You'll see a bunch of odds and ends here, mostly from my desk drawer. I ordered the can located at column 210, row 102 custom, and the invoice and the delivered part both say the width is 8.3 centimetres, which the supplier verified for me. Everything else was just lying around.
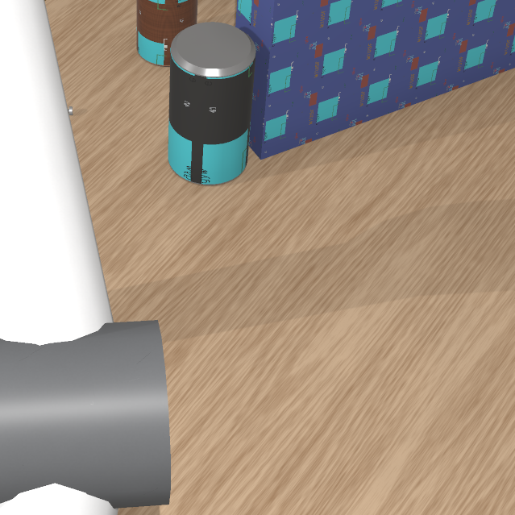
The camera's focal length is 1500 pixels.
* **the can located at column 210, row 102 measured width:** 8.3 centimetres
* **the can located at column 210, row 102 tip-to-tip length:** 17.1 centimetres
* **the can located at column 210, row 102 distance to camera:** 149 centimetres
